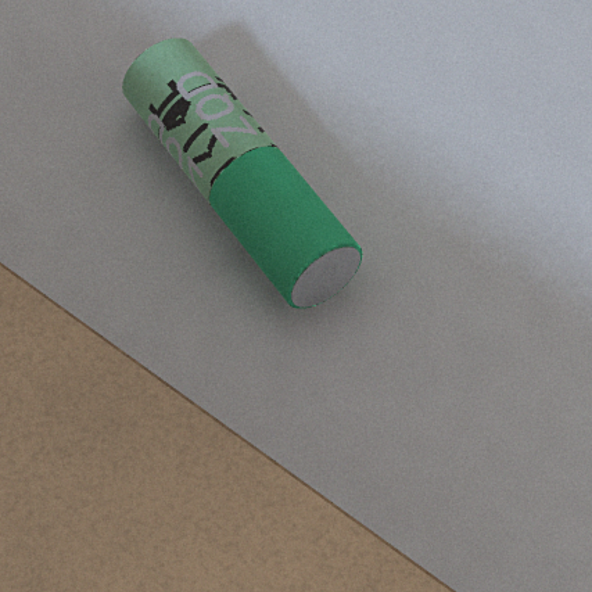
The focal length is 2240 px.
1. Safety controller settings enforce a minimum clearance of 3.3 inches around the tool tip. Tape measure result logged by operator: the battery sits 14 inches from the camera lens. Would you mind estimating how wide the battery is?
0.6 inches
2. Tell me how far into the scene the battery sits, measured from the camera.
14 inches
